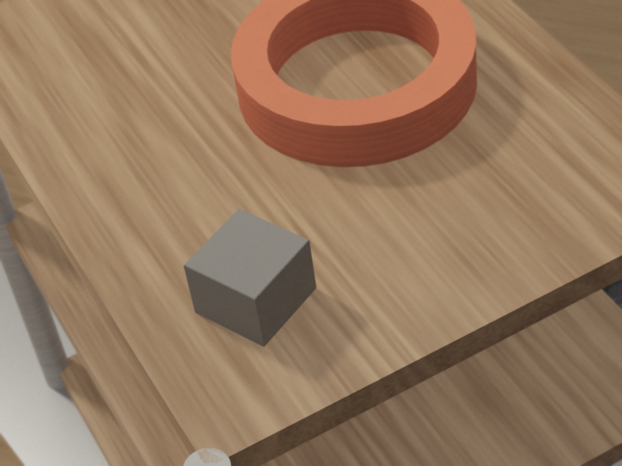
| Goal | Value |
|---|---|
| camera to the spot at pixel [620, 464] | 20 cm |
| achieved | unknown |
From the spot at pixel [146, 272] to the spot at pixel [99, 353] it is 16 cm.
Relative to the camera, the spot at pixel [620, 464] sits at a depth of 84 cm.
